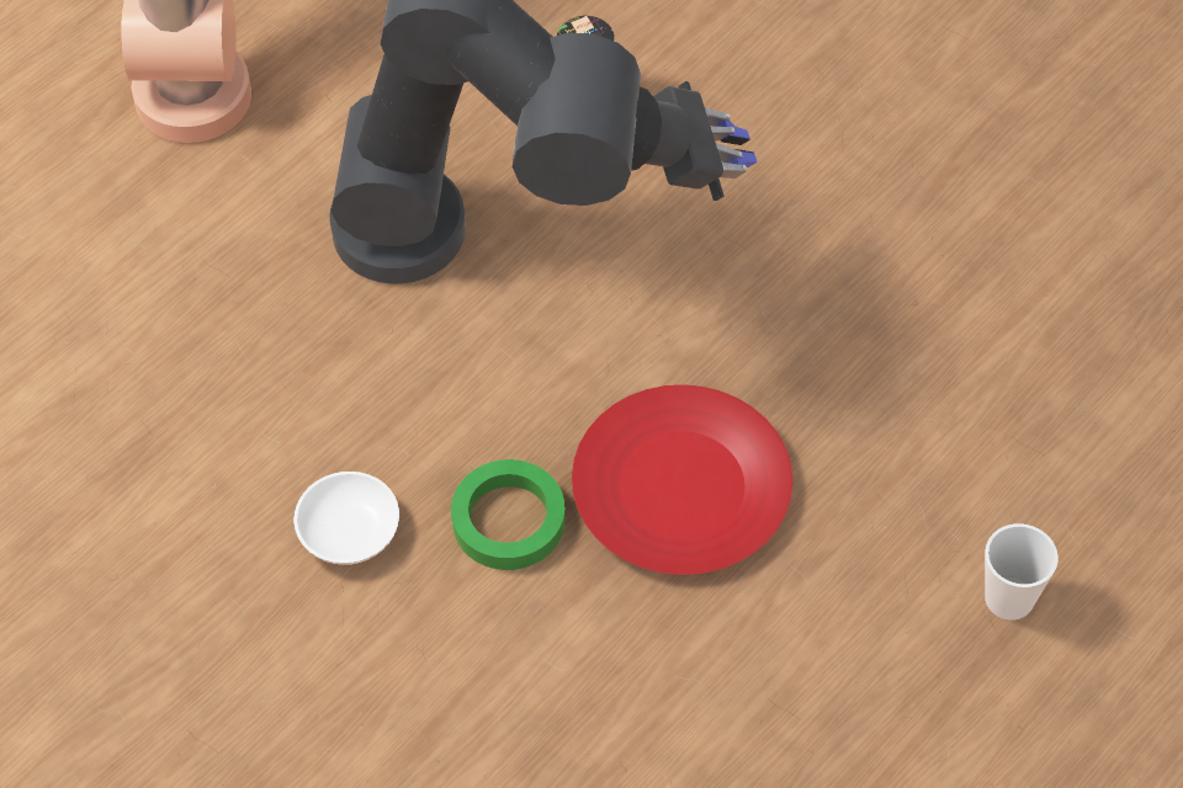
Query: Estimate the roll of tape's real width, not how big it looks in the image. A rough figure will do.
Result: 11 cm
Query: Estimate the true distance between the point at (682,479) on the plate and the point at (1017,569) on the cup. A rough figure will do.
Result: 33 cm
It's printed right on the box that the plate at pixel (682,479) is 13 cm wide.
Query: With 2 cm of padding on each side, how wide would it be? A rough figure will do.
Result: 17 cm
